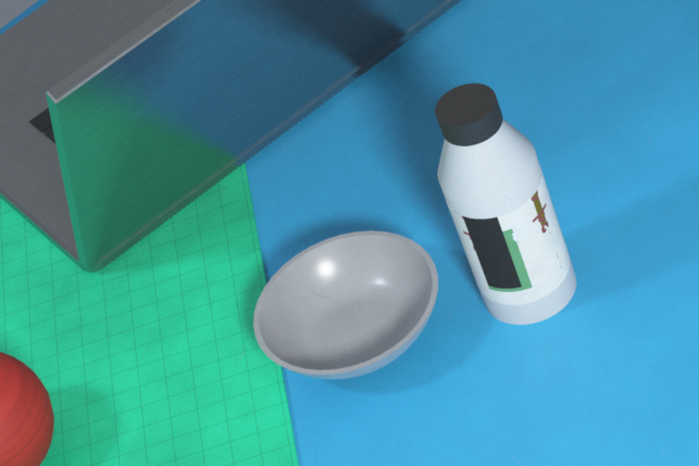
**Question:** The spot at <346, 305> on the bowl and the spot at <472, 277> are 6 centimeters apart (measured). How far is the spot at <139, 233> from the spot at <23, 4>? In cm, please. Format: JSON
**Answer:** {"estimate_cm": 140.5}

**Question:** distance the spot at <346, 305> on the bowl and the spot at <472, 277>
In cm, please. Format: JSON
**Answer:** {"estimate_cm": 6}

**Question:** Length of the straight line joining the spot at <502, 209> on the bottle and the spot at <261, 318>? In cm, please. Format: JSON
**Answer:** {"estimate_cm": 13.5}

